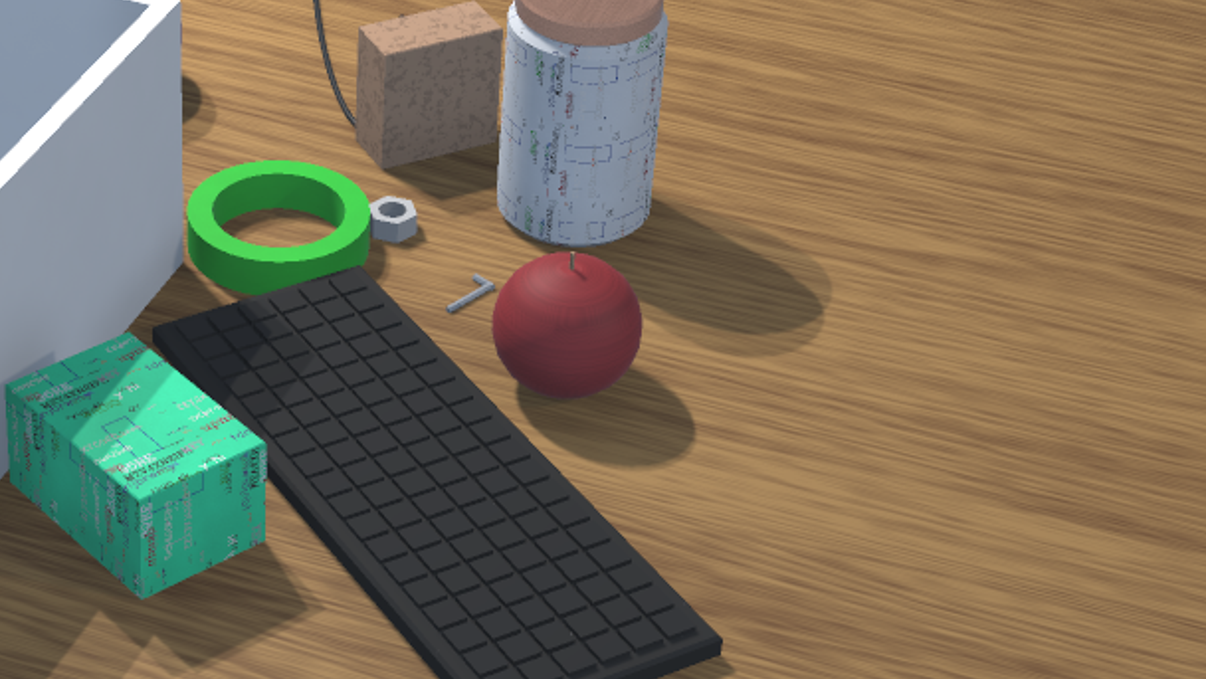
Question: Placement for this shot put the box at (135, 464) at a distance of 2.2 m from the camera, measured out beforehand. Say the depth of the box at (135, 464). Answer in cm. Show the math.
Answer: Depth = 220.0 cm (as stated)
Answer: 220.0 cm
